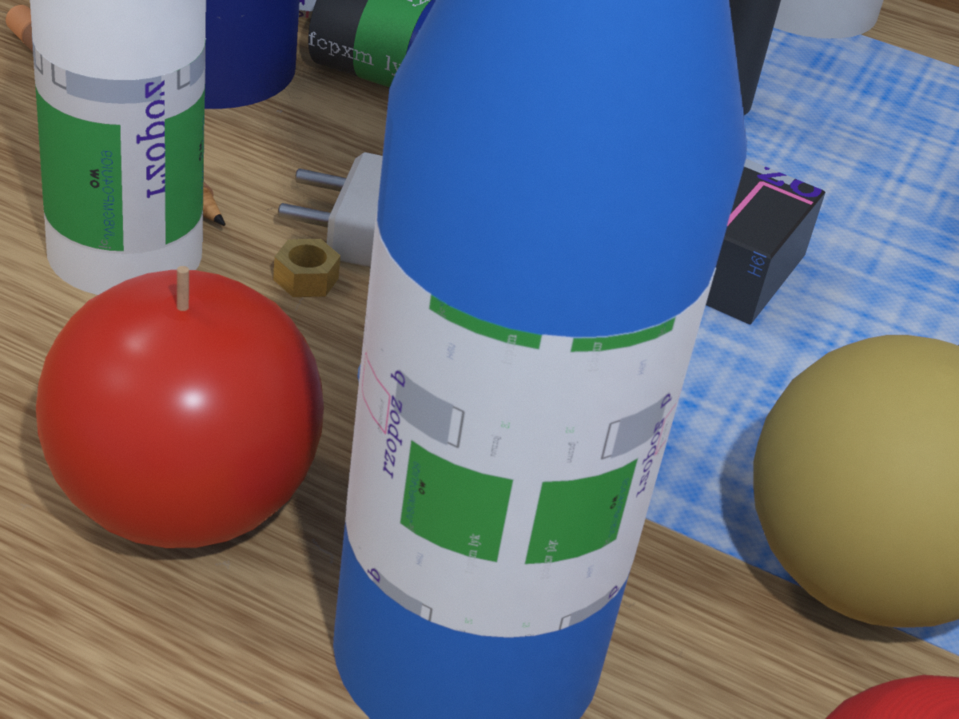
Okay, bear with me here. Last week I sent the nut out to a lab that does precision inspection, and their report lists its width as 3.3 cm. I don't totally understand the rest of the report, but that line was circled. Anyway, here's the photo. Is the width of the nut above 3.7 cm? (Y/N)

N

